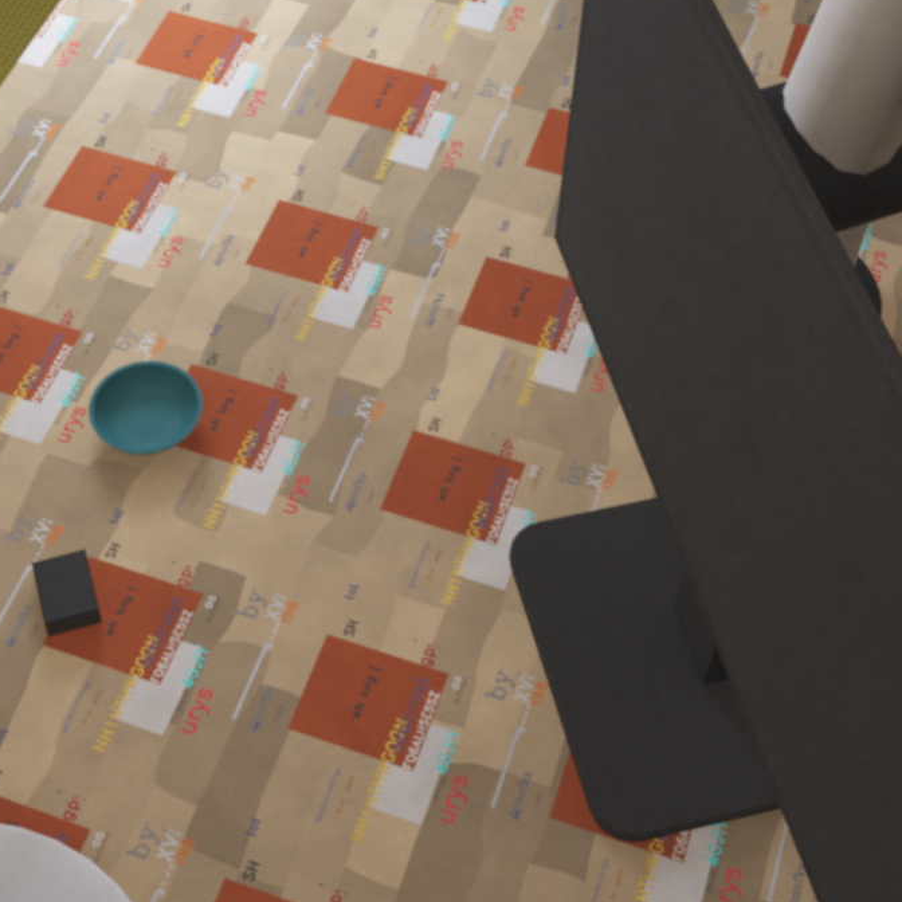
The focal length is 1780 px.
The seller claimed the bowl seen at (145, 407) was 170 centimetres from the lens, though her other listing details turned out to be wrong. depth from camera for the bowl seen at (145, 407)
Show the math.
Actual size ≈ 7.7 cm
Endpoints: (89, 408), (202, 408)
Size in pixels = 202 − 89 = 113 px
Distance = focal length × actual size / size in pixels = 1780 × 7.7 / 113 = 121.3 cm
